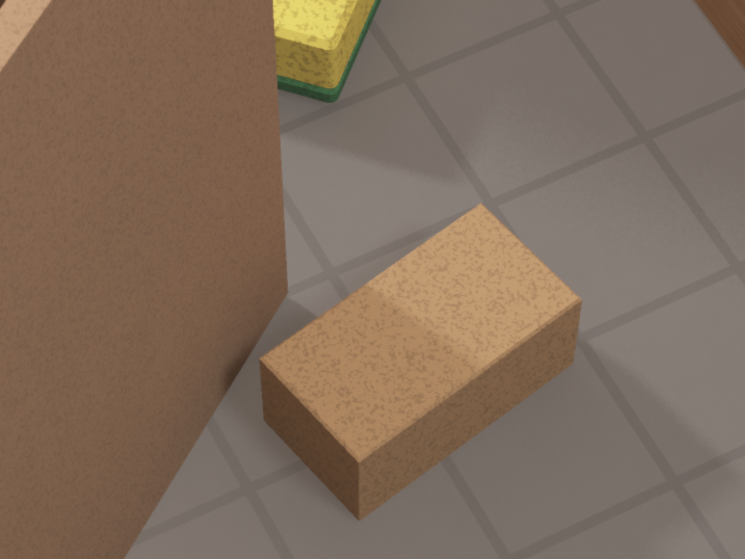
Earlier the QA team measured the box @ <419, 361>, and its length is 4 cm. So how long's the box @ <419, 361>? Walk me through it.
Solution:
True size = 4.0 cm (as stated)
So the length is 4.0 cm.
